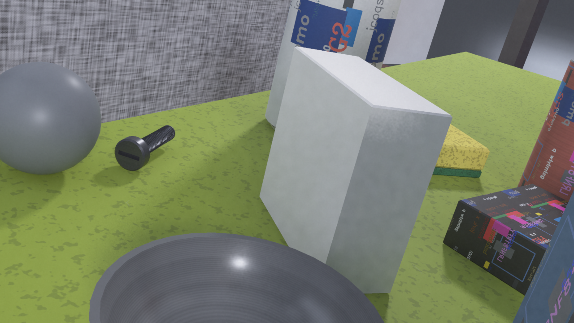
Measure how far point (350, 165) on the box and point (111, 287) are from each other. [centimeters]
Approx. 10.3 cm.
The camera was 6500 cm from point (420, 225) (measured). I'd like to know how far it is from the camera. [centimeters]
6500 cm can't be right. It looks like about 34.4 cm.
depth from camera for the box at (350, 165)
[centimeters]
Approx. 23.1 cm.
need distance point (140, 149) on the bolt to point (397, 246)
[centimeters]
Approx. 15 cm.
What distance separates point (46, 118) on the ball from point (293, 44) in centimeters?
Approx. 19.7 cm.
